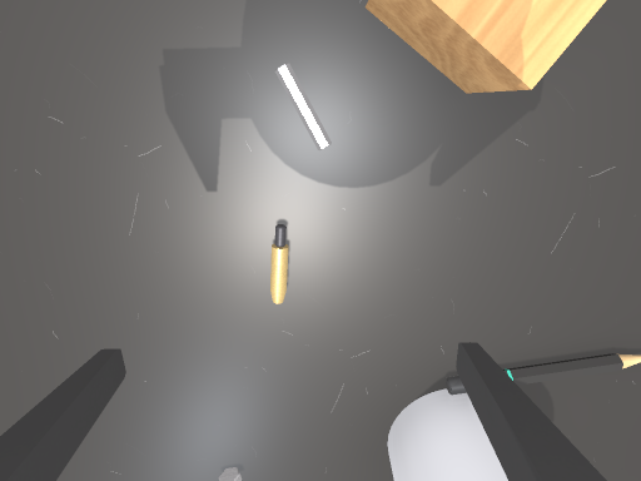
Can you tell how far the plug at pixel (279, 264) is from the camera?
The plug at pixel (279, 264) sits about 7.9 inches away.
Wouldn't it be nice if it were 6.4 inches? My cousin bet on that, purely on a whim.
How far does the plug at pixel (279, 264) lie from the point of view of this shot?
Roughly 7.9 inches.
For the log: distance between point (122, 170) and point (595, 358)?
Close to 10.7 inches.
